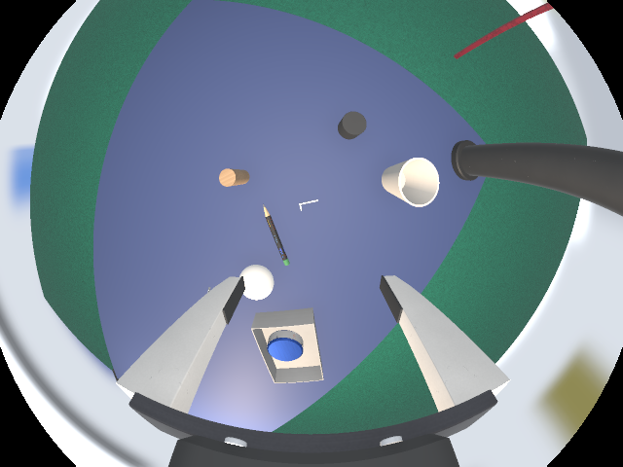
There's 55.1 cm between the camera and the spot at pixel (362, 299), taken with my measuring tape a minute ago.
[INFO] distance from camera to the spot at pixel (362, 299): 55.1 cm.
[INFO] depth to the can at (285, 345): 53 cm.
